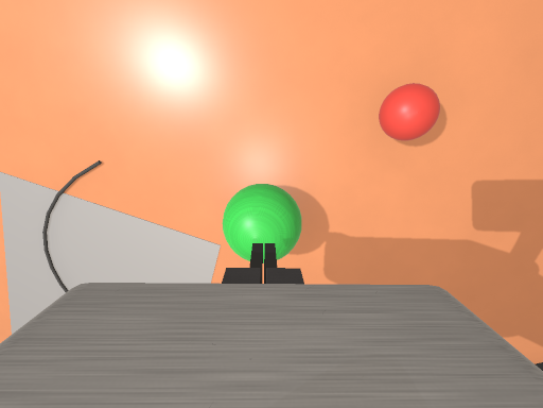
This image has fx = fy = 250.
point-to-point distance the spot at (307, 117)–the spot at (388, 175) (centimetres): 8.8
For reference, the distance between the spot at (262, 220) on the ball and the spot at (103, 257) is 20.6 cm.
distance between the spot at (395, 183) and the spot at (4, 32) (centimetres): 34.9
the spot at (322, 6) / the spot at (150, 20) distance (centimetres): 13.1
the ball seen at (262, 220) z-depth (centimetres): 16.9
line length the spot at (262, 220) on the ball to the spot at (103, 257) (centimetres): 20.6
